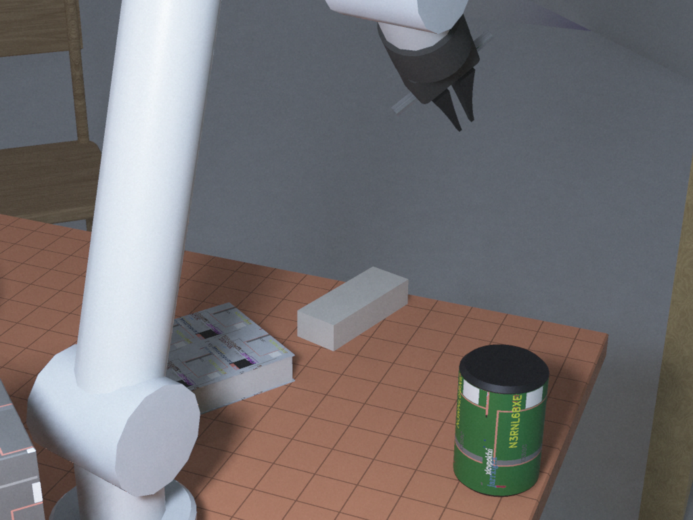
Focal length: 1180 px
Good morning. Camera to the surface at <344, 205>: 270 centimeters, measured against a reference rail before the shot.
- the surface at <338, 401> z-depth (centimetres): 81.8
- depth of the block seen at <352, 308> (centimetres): 89
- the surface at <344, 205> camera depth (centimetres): 270
